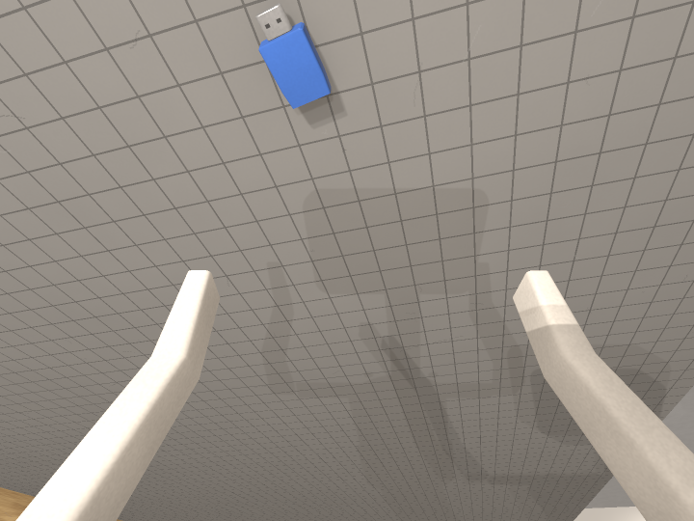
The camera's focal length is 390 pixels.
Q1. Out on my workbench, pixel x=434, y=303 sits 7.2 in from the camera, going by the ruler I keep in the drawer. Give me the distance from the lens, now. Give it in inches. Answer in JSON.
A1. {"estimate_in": 7.2}

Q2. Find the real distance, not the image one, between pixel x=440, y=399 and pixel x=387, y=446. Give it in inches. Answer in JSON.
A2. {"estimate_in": 4}

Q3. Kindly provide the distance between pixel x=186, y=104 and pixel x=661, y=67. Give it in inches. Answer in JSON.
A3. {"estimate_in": 5.1}

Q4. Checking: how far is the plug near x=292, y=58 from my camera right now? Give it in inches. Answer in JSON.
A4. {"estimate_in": 3.9}

